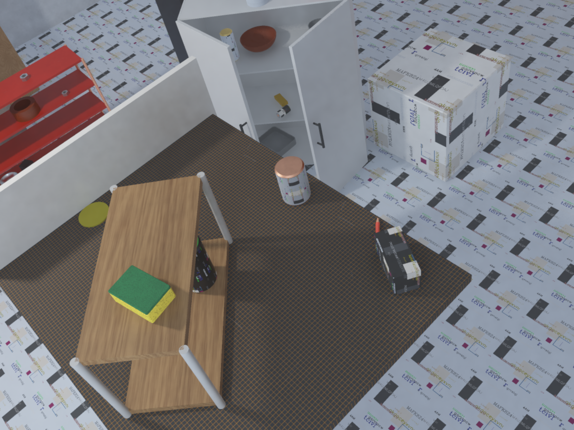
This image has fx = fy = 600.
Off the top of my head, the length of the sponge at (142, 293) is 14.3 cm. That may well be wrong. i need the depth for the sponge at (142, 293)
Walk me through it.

Physical size ≈ 10.8 cm
Opposite edges: (118, 278), (166, 307)
Size in the image = √((166 − 118)² + (307 − 278)²) = 56 px
Distance = focal length × physical size / size in the image = 600 × 10.8 / 56 = 115.7 cm
